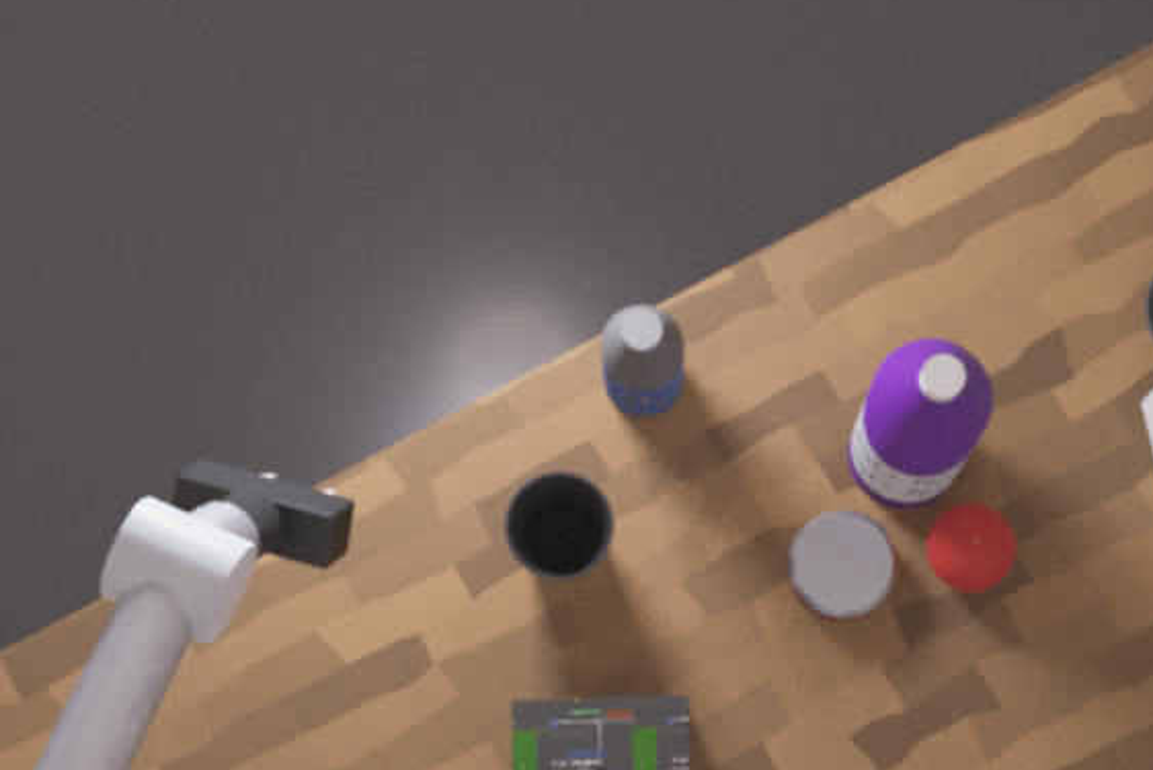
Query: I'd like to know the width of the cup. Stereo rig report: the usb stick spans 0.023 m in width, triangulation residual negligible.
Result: 0.08 m
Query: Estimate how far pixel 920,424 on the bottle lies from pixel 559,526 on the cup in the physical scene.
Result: 0.37 m
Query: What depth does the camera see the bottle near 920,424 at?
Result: 1.86 m
